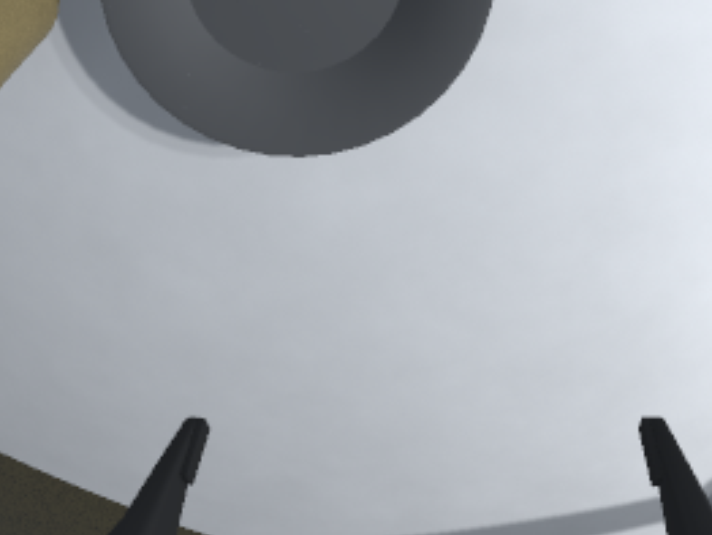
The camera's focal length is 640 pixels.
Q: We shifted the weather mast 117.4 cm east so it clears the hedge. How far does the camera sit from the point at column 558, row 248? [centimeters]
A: 32.8 cm
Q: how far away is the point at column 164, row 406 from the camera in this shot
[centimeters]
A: 44.1 cm
